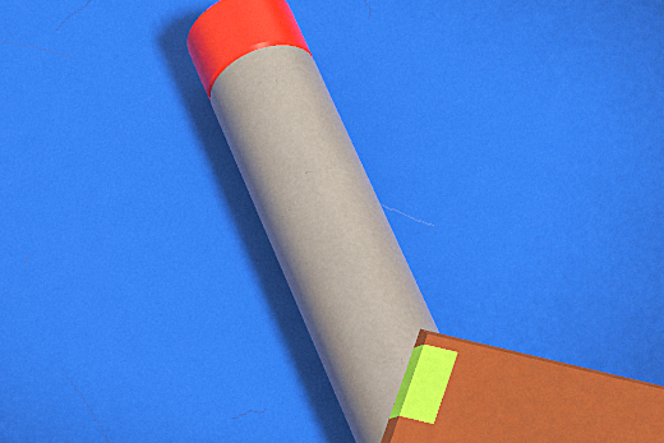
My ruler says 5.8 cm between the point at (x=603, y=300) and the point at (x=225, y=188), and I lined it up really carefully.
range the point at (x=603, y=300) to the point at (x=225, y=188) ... 5.8 cm.
